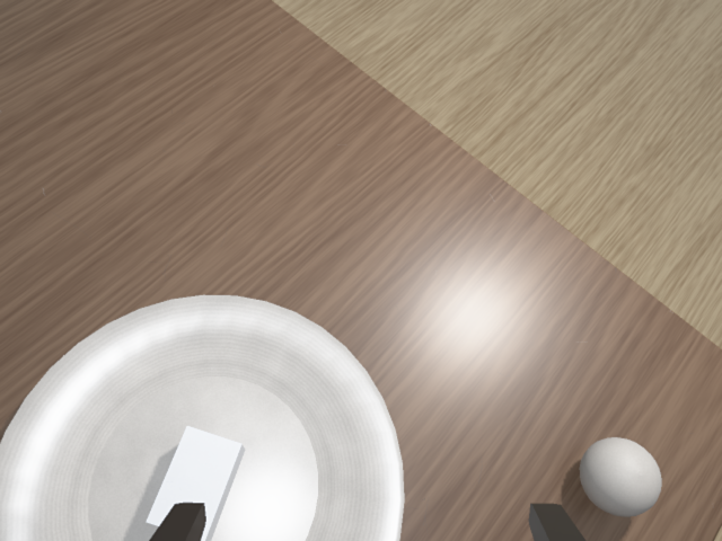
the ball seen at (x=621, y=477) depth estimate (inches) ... 11.2
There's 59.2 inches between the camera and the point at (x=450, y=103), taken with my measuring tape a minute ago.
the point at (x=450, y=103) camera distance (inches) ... 59.2
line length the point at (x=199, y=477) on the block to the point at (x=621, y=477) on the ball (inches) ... 8.2
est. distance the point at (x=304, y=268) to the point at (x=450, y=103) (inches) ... 49.9
